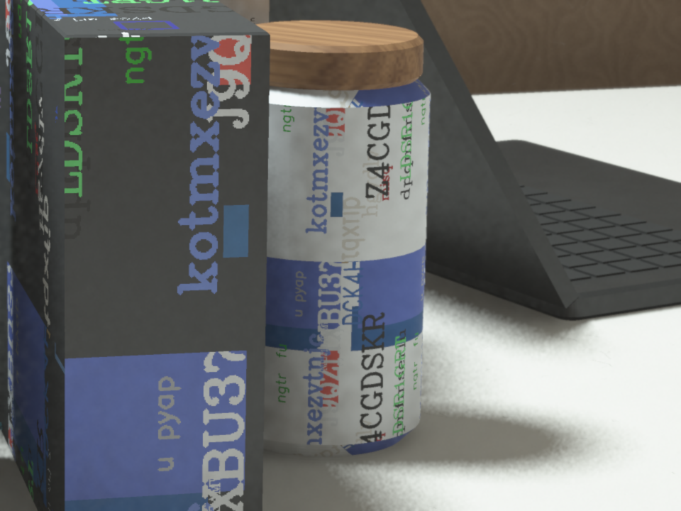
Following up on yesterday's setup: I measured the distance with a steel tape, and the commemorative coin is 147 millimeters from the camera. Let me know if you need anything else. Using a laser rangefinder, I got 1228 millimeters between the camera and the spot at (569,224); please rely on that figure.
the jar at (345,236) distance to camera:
881 millimeters
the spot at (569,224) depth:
1228 millimeters
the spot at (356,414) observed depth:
897 millimeters
